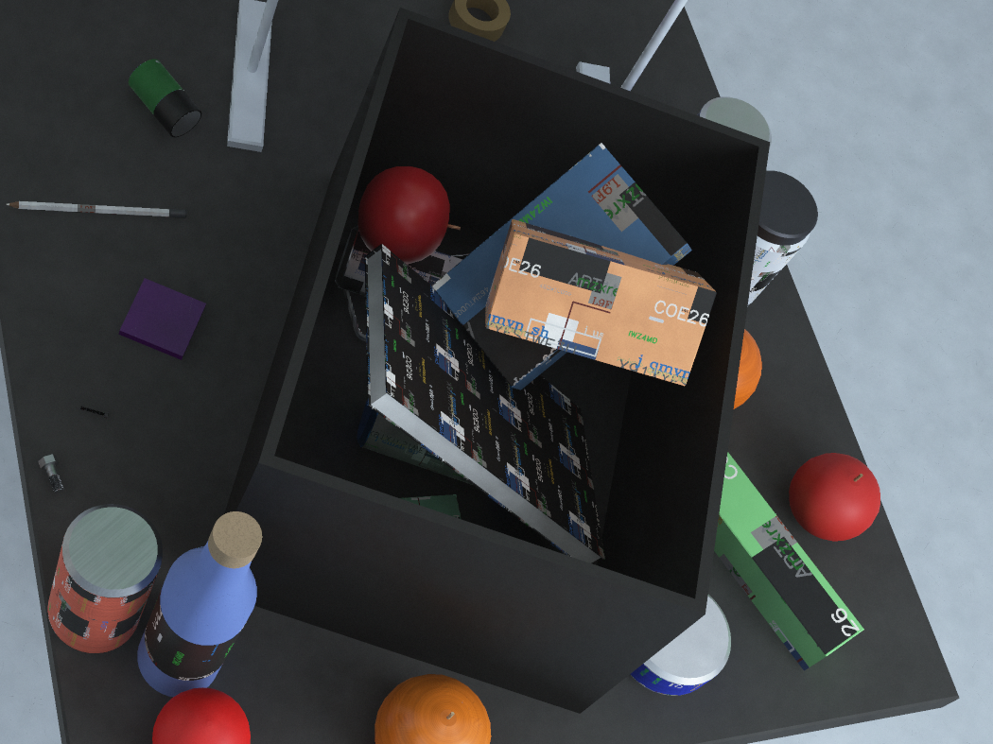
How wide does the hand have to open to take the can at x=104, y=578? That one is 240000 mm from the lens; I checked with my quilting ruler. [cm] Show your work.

240000 mm can't be right, so I'll go by the picture.
Depth ≈ 106.3 cm
Edges: (57, 561), (148, 596)
Size in pixels = √((148 - 57)² + (596 - 561)²) = 97 px
Focal length ≈ 1630 px
Real size = depth × size in pixels / focal length = 106.3 × 97 / 1630 = 6.3 cm
